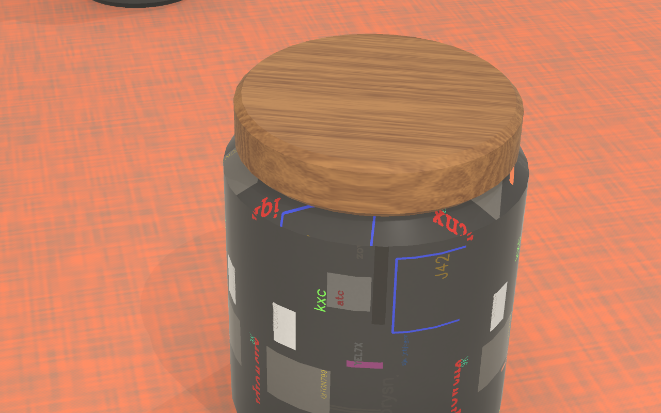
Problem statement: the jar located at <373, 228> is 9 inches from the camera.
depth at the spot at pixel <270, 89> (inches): 10
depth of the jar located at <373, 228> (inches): 9
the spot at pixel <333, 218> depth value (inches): 9
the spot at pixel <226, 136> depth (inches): 15
